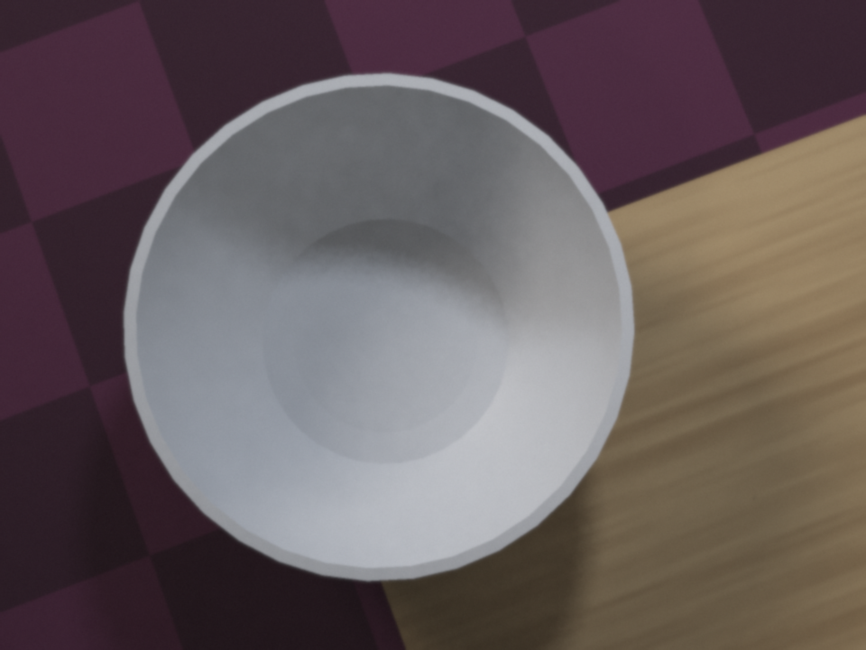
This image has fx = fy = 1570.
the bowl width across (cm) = 12.3
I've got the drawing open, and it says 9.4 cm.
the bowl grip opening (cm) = 9.4
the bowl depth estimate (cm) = 32
